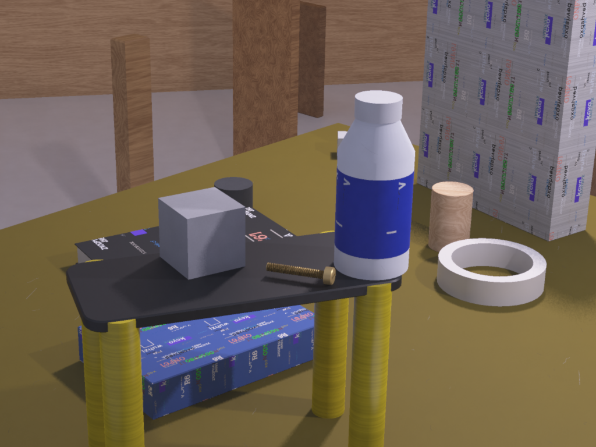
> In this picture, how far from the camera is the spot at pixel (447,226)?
The depth is 112.7cm.
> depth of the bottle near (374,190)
Its depth is about 71.9cm.
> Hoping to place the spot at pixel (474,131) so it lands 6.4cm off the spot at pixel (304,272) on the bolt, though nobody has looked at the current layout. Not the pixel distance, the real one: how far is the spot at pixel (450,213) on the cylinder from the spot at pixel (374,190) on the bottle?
The distance is about 41.5cm.
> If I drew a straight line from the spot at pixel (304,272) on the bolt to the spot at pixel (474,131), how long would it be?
Estimated: 53.7cm.
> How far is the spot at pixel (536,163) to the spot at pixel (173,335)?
That's roughly 45.2cm.
